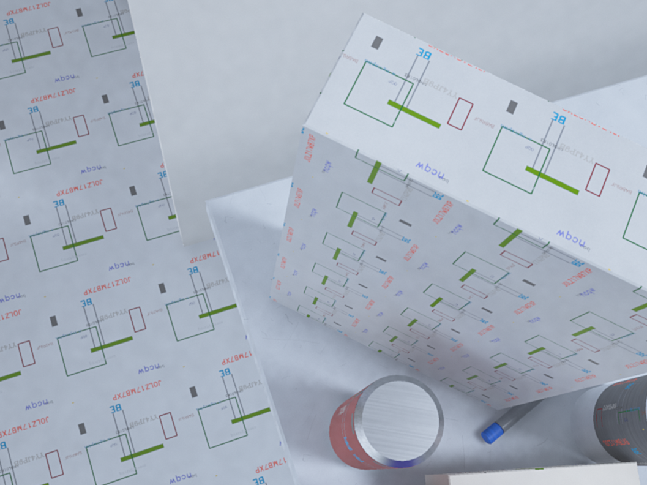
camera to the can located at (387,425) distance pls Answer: Somewhere near 44.9 cm.
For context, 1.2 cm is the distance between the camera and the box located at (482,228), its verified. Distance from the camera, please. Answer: That 1.2 cm doesn't fit this picture. I'd estimate 31.5 cm.
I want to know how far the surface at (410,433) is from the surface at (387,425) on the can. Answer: I get 1.4 cm.
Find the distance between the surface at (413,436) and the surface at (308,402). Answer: They're about 14.6 cm apart.
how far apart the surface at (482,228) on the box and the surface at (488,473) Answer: They're about 25.7 cm apart.
